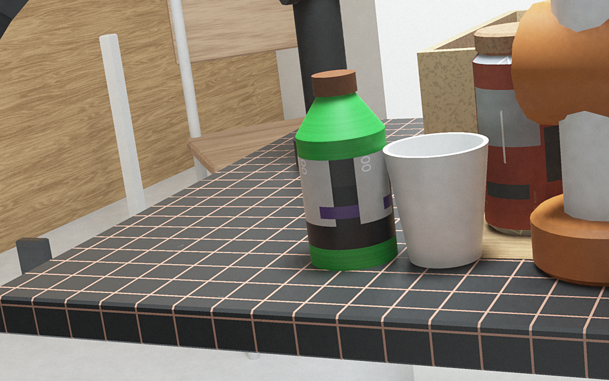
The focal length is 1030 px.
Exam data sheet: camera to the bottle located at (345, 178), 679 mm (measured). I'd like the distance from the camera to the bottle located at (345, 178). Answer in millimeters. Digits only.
679
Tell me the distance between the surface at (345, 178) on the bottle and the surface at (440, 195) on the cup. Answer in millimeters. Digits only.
65
